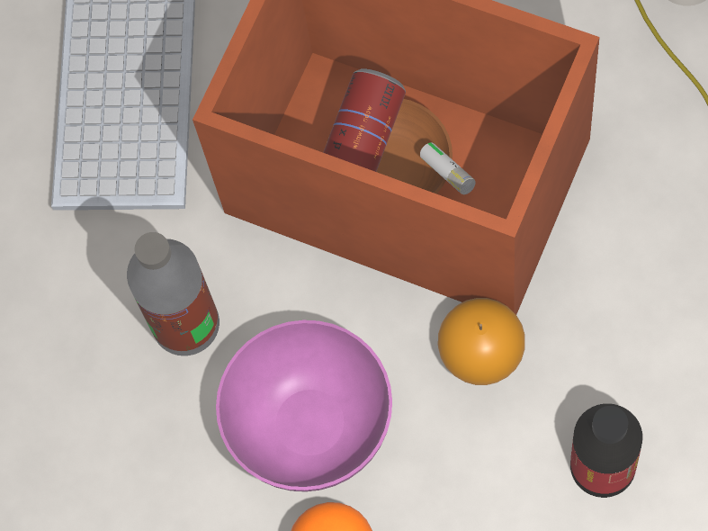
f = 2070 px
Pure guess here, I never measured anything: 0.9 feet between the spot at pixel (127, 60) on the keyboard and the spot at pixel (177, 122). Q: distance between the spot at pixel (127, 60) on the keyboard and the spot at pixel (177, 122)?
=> around 0.3 feet
